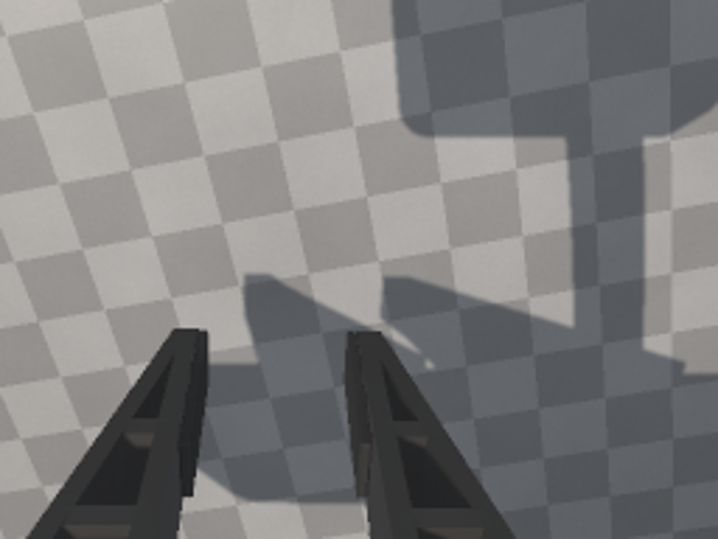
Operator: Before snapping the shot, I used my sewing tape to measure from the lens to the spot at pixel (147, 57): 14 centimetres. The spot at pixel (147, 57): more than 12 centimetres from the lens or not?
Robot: Yes
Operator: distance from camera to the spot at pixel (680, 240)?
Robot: 17 centimetres
